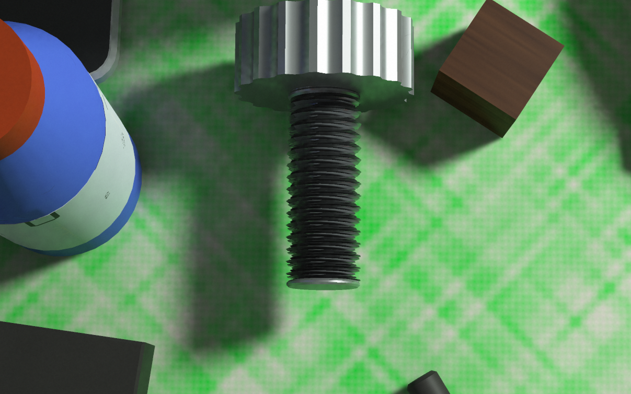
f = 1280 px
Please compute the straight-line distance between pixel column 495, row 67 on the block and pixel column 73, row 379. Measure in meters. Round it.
The distance is about 0.14 m.
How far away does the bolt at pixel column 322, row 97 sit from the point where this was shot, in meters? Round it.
It's about 0.33 m away.
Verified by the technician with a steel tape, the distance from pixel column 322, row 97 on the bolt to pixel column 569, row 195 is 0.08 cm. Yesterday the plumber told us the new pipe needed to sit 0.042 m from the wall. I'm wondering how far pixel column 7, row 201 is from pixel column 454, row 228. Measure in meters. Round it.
Estimated: 0.14 m.
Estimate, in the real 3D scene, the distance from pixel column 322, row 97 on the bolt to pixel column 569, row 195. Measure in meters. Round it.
0.08 cm can't be right. It looks like about 0.08 m.
